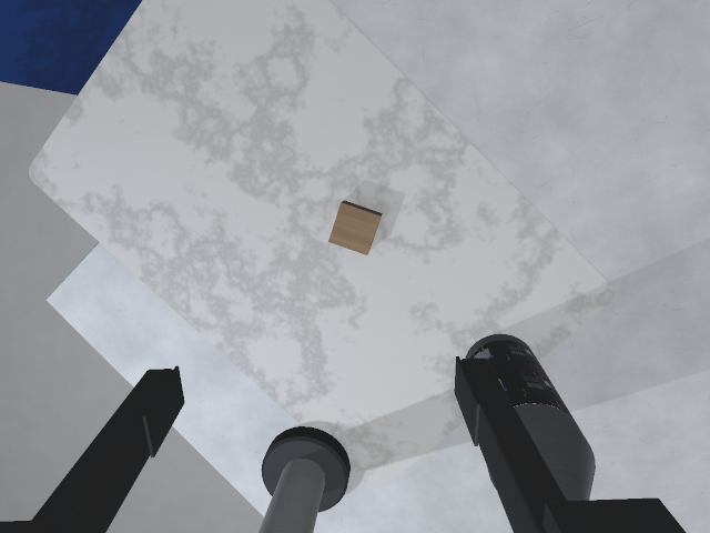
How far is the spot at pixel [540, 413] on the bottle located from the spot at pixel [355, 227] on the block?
I get 20.3 cm.
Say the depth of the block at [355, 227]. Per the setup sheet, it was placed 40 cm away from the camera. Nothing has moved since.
It's 40 cm.
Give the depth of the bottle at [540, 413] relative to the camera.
Depth: 29.6 cm.
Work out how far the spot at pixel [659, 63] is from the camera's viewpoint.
That's 36.2 cm.
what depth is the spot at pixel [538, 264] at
It's 40.9 cm away.
